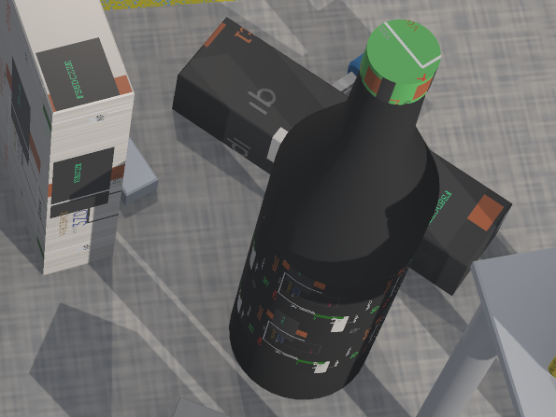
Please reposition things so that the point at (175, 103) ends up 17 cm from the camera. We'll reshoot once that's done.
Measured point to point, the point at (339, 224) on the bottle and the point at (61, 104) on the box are 13.9 cm apart.
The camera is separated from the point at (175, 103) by 110.6 cm.
